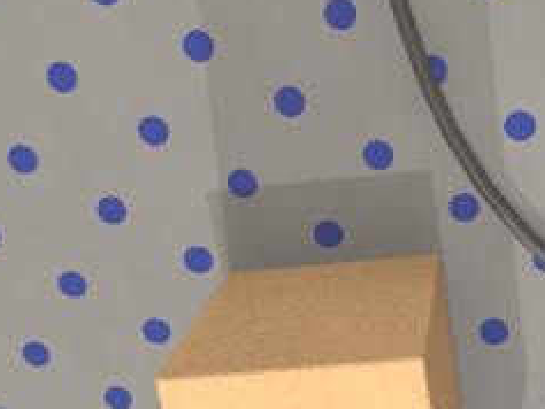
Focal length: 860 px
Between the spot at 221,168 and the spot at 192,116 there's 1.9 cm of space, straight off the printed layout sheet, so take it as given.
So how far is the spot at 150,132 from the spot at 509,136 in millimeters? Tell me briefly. It comes to 113 mm.
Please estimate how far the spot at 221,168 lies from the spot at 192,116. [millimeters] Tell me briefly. 19 mm, going by the figure you gave.
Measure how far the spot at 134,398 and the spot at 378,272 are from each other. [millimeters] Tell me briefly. 106 mm
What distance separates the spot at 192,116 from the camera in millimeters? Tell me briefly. That's 277 mm.
